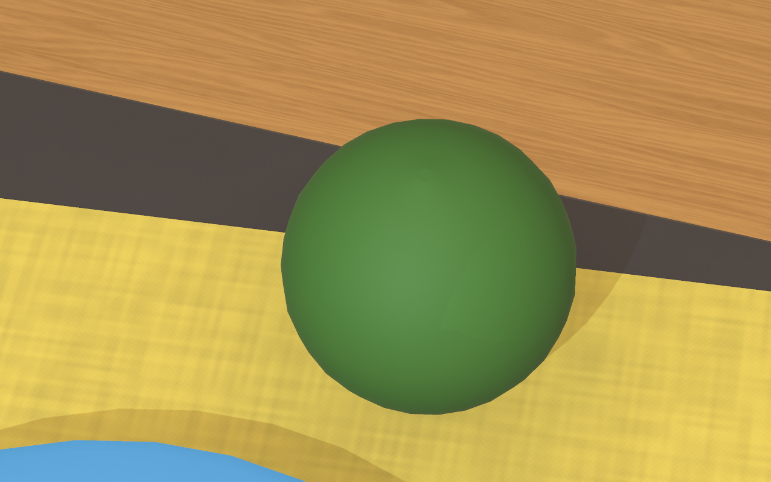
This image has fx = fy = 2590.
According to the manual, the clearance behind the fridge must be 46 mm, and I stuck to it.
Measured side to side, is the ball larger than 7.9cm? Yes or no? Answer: No
